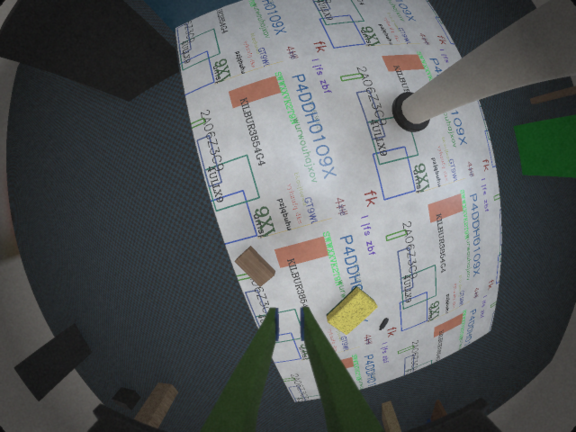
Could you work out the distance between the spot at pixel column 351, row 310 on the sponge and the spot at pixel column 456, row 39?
205.7 centimeters
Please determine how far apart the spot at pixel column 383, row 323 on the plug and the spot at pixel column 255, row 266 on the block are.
34.5 centimeters
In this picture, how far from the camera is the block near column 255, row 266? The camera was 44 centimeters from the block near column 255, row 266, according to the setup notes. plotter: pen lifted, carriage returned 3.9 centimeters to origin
44 centimeters
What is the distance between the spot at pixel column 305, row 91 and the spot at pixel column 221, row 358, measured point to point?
182.9 centimeters
